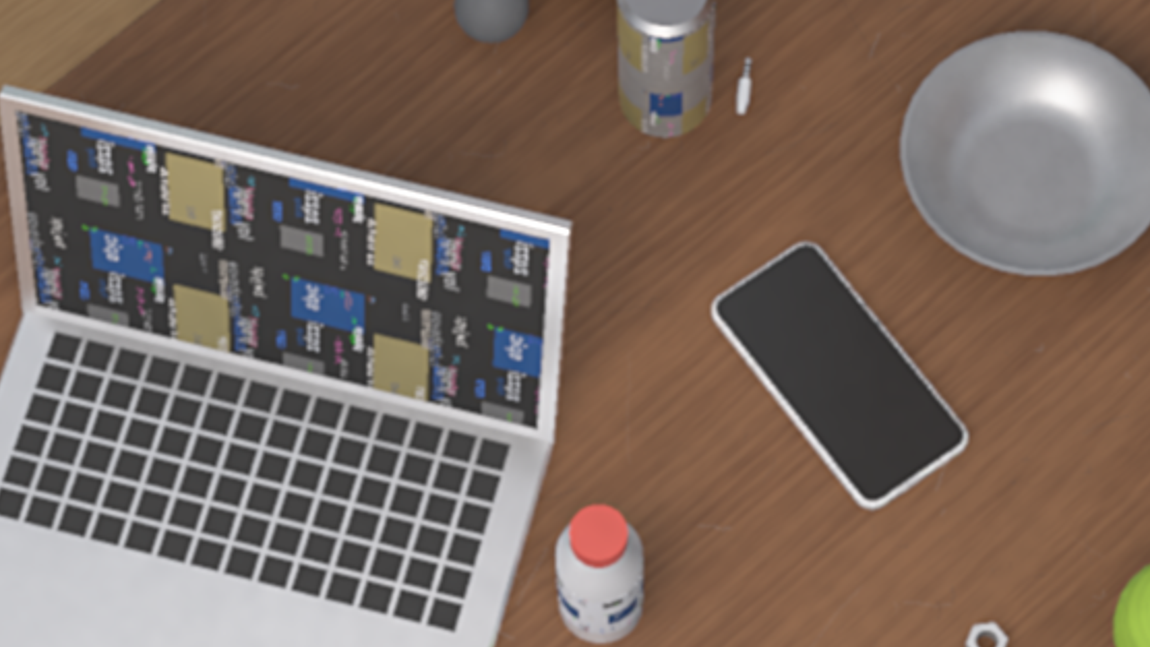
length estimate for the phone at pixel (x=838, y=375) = 15 cm.
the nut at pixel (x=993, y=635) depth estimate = 203 cm.
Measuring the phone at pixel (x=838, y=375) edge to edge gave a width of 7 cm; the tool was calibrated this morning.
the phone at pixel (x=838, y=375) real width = 7 cm.
